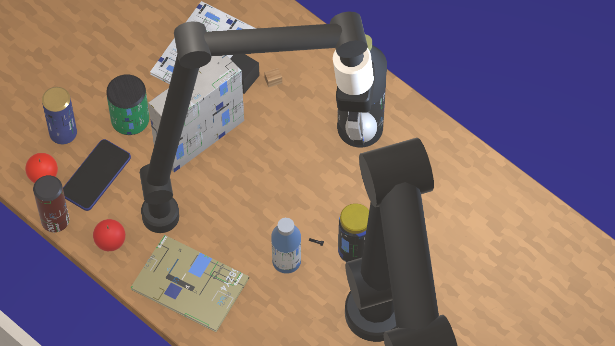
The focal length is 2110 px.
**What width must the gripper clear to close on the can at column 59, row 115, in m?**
0.05 m

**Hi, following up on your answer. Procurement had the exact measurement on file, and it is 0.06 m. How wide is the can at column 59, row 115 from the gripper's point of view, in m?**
0.06 m

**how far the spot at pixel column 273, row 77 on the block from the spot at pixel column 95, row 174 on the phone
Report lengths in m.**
0.46 m

